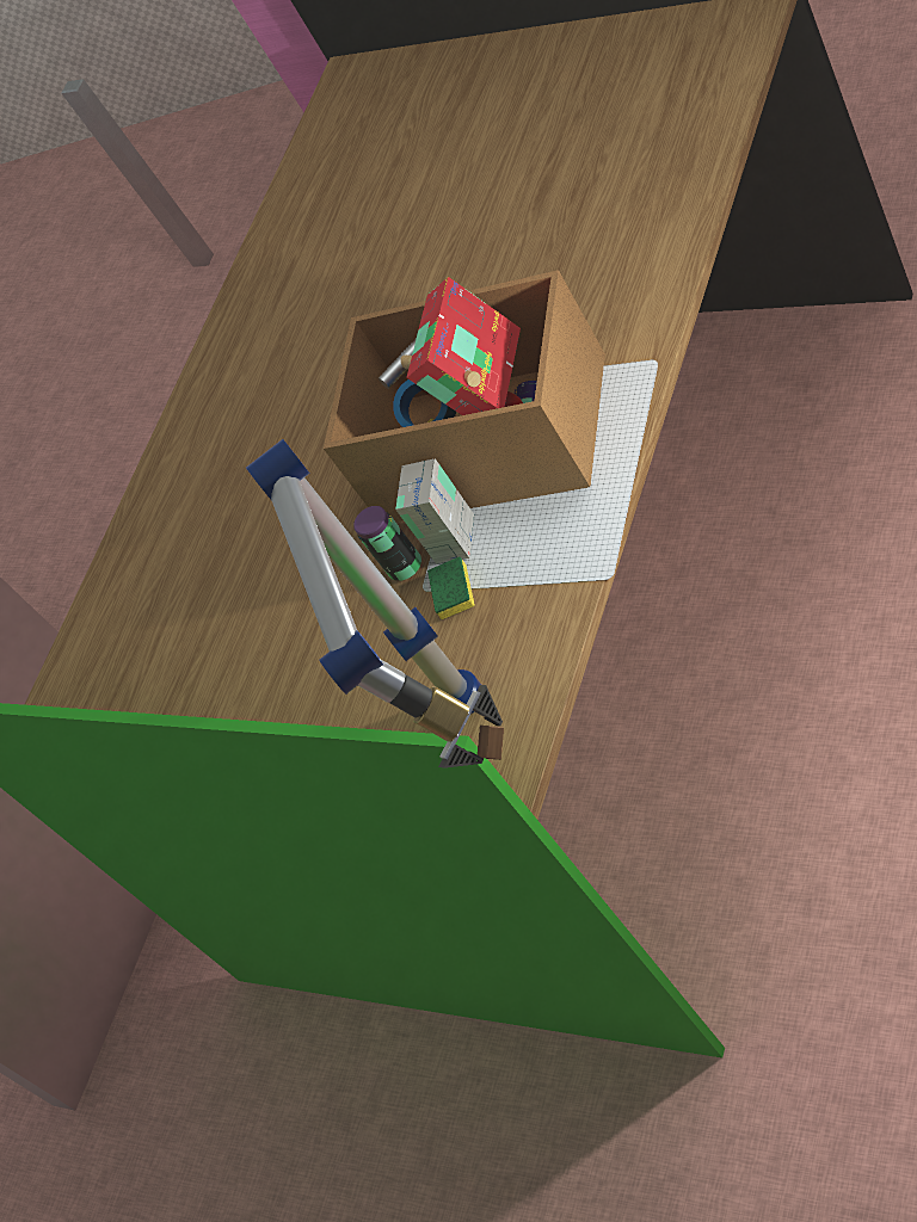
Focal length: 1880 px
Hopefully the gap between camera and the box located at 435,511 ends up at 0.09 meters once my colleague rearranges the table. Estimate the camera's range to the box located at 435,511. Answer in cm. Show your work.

Actual size ≈ 19.2 cm
Opposite edges: (402, 466), (467, 557)
Size in the image = √((467 − 402)² + (557 − 466)²) = 112 px
Depth = focal length × actual size ÷ size in the image = 1880 × 19.2 ÷ 112 = 322.3 cm
